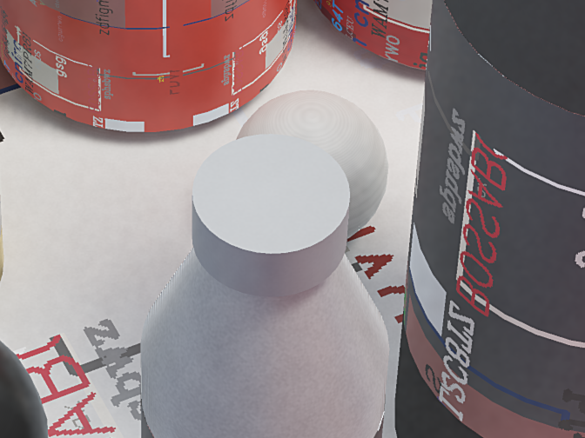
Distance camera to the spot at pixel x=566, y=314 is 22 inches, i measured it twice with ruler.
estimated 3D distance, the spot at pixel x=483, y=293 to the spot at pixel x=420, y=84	6 inches
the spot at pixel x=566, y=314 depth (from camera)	22 inches
